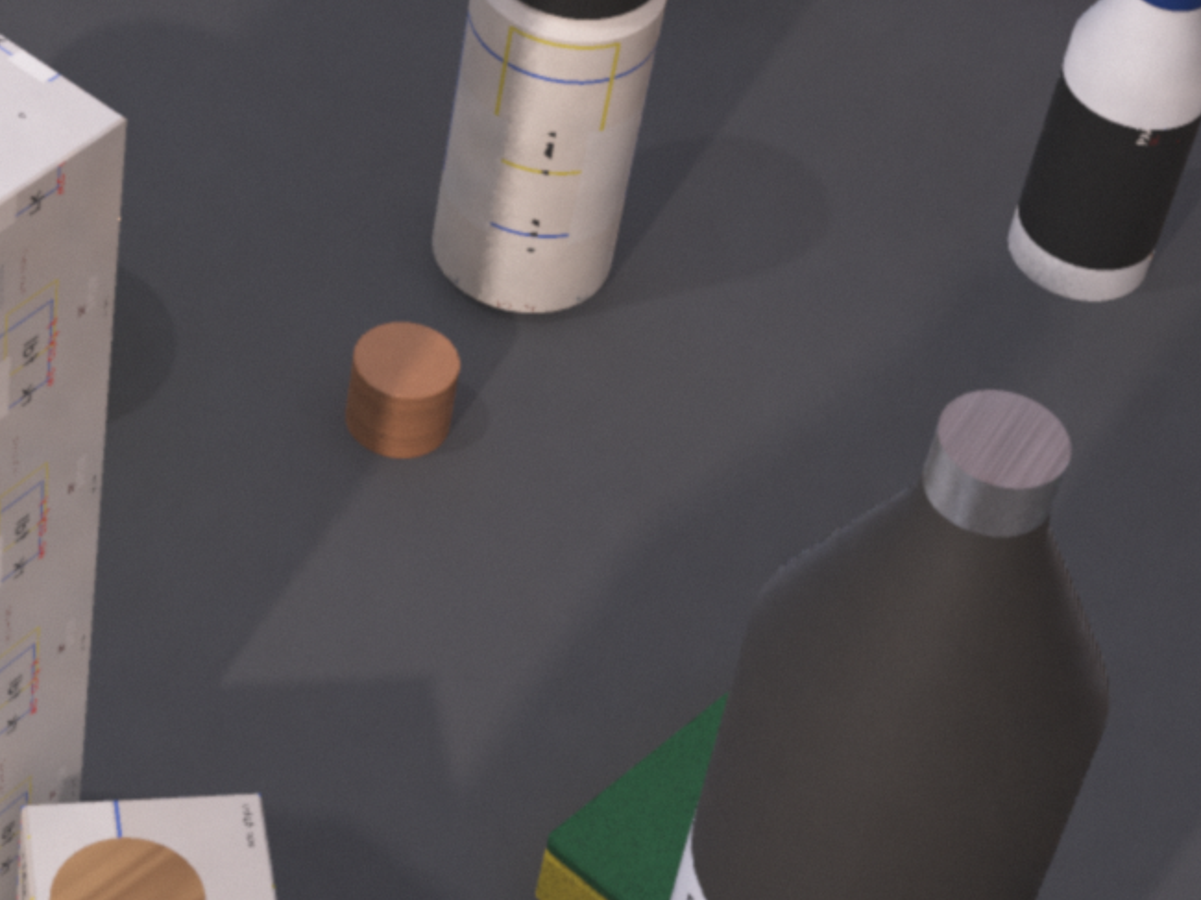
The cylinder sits 1192 millimeters from the camera.
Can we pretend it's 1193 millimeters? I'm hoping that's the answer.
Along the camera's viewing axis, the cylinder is 1192 millimeters out.
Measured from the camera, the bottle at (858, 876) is 862 millimeters away.
